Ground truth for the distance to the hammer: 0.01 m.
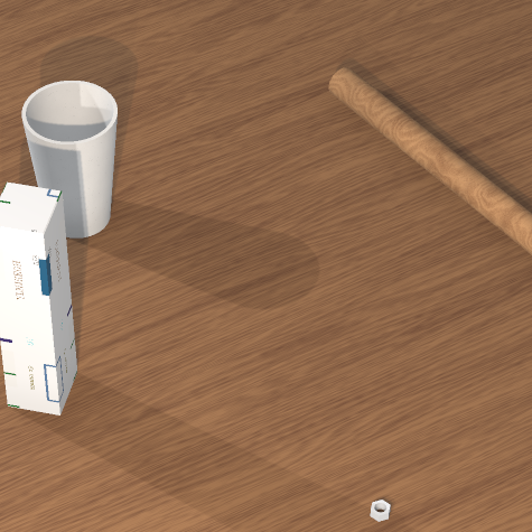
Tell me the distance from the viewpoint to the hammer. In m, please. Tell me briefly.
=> I think there's been a mix-up: it looks like 2.09 m, not 0.01 m.
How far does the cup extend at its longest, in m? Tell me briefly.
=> around 0.12 m
